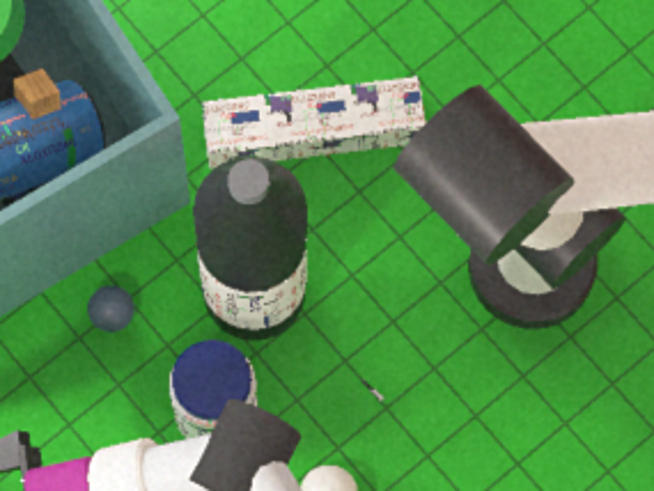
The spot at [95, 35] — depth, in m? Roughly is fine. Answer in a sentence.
It's roughly 2 m from the lens.
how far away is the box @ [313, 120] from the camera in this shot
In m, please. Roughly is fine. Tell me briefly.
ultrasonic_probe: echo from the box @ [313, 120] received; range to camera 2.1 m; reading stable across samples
2.1 m, as you mentioned.
